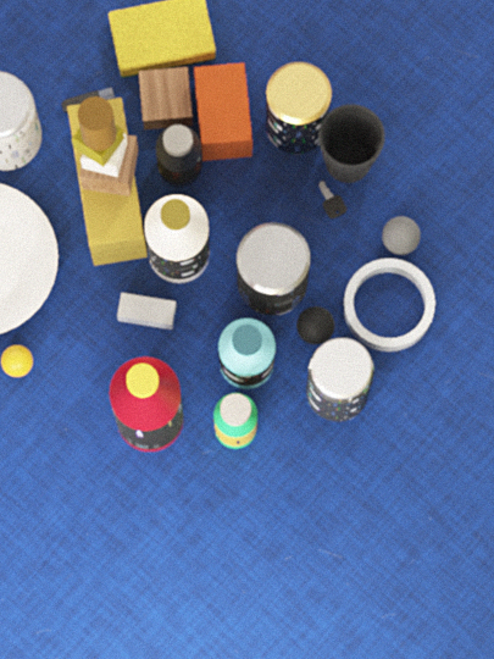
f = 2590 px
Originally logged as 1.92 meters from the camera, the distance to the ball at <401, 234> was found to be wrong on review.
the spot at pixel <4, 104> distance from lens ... 2.63 meters.
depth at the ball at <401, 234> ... 2.69 meters.
